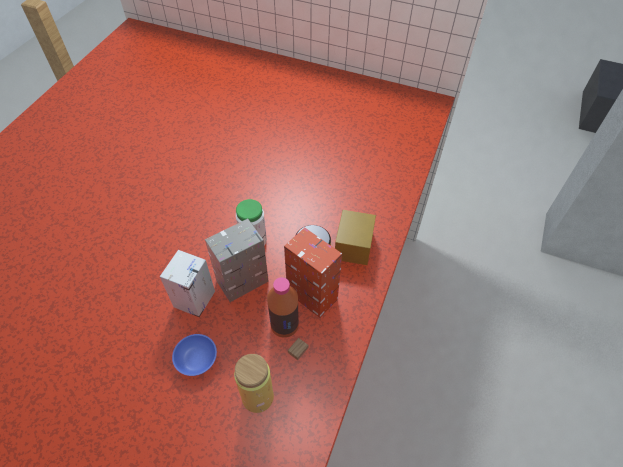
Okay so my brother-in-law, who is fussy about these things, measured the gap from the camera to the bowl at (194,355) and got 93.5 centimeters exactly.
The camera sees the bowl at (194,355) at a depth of 93.5 centimeters.
